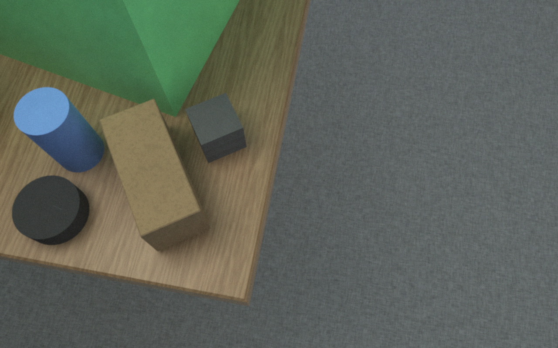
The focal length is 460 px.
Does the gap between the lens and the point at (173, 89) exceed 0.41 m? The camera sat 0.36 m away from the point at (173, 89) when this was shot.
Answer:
No
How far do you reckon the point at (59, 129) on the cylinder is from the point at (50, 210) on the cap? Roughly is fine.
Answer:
Approx. 0.06 m
